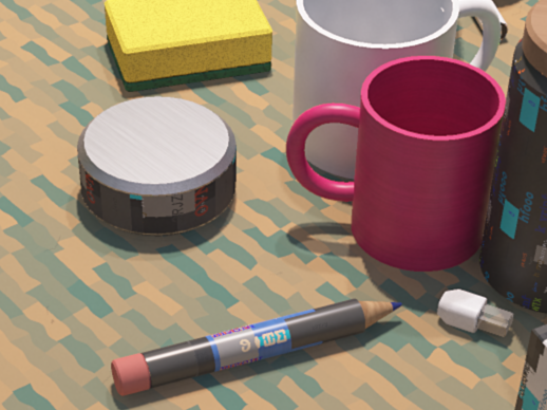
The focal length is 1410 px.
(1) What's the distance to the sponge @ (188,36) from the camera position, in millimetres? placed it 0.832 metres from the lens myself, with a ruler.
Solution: 832 millimetres
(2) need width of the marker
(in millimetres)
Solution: around 17 millimetres
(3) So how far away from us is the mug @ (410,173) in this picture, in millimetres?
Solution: around 693 millimetres
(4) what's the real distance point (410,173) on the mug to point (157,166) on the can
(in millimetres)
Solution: around 135 millimetres
